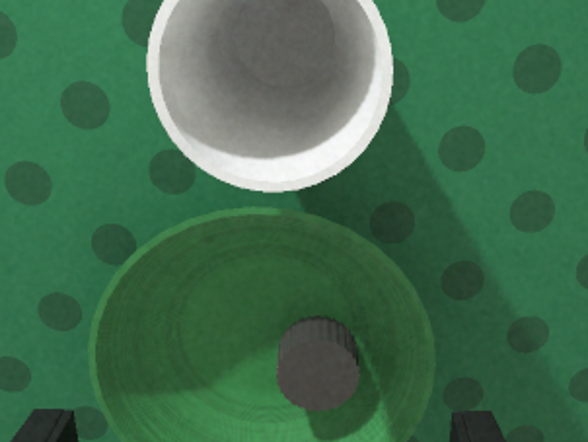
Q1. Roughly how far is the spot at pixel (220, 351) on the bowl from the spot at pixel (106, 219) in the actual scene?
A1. 82 mm

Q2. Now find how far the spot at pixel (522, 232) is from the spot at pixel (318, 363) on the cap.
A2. 110 mm

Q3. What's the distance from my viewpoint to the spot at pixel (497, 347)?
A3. 338 mm

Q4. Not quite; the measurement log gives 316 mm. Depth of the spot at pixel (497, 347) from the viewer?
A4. 316 mm

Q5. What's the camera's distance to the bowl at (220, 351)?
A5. 316 mm

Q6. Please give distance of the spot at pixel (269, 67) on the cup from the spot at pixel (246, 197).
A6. 55 mm

